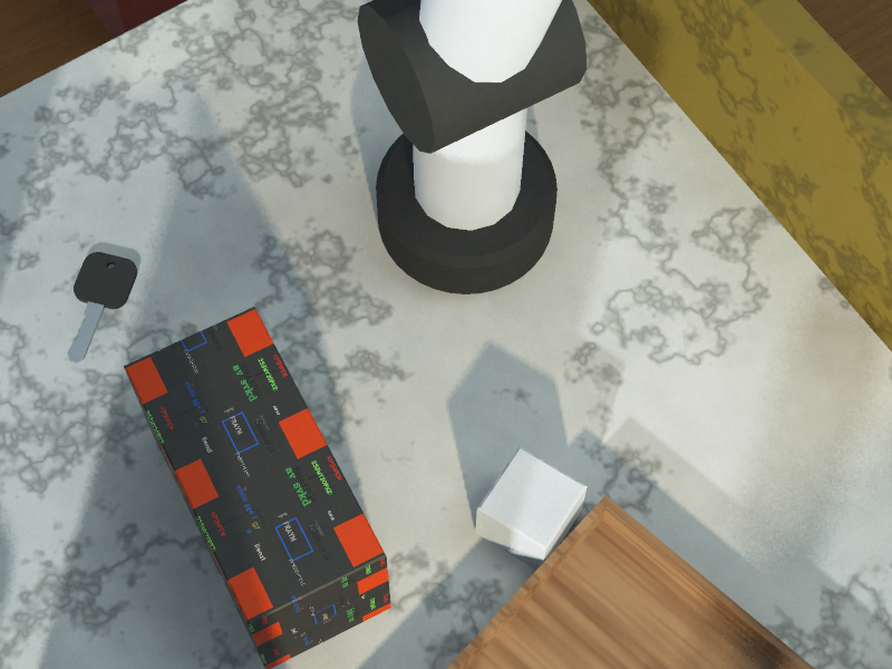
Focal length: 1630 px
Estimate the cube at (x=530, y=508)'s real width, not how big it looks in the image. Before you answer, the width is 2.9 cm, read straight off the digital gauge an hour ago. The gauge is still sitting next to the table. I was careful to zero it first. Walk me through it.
True size ≈ 2.9 cm (from the question)
Answer: 2.9 cm
